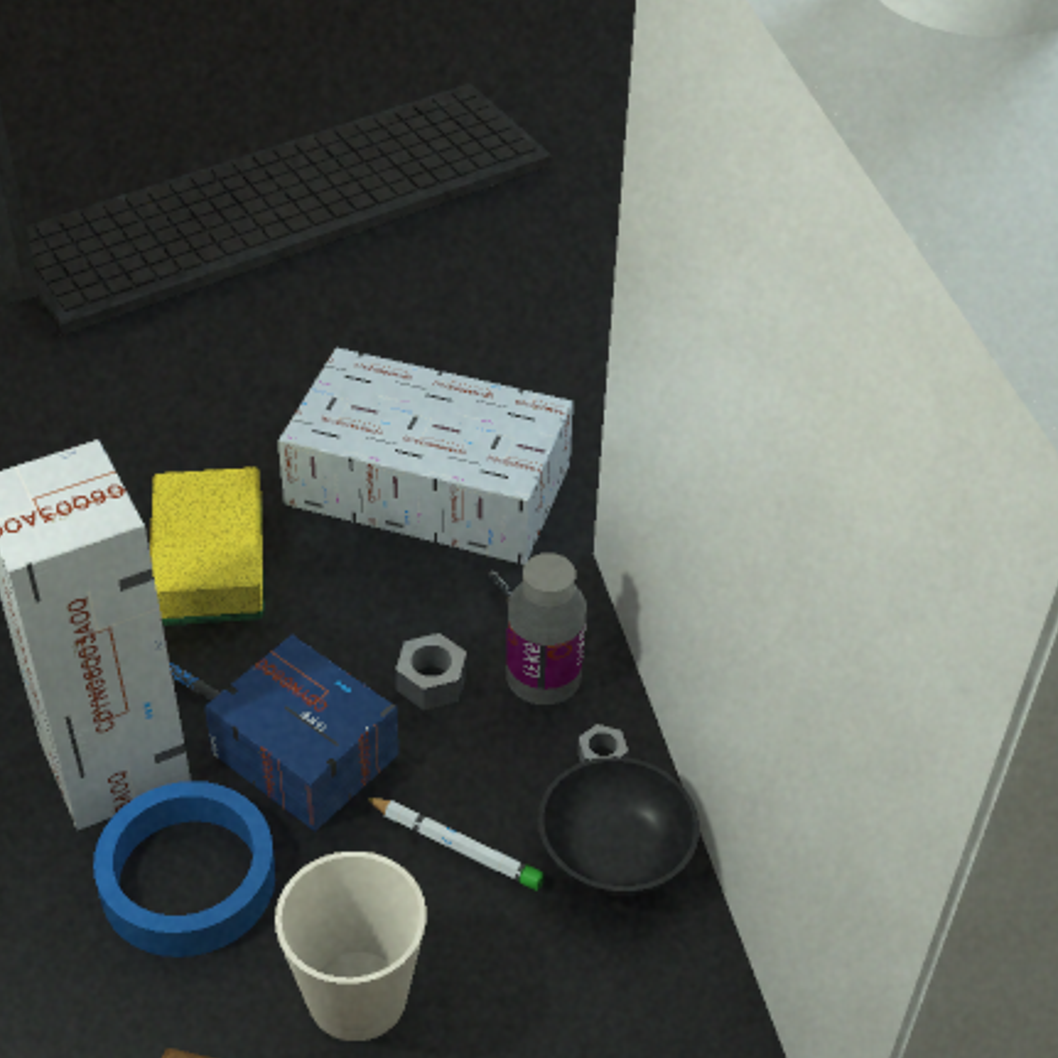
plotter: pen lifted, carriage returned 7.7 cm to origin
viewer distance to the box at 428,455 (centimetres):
110.9
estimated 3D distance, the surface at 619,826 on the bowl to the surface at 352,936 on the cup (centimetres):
16.6
